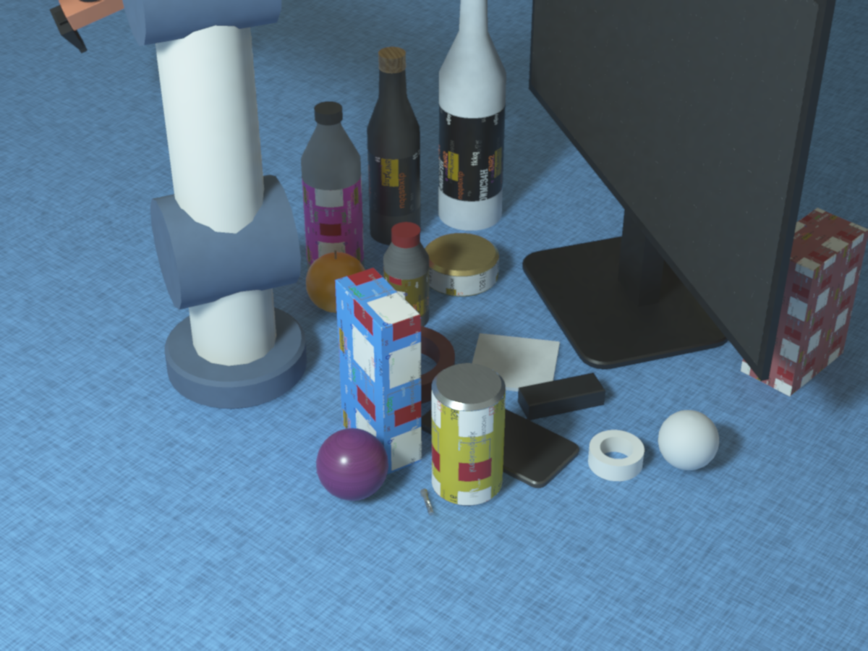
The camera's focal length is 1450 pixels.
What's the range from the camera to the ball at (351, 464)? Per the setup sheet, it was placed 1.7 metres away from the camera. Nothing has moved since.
1.7 metres
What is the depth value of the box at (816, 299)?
1.84 metres
